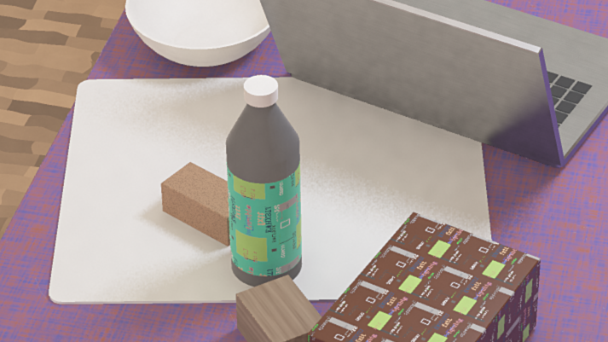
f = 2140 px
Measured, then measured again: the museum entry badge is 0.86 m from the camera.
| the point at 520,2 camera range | 2.35 m |
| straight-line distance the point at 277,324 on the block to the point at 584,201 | 0.37 m |
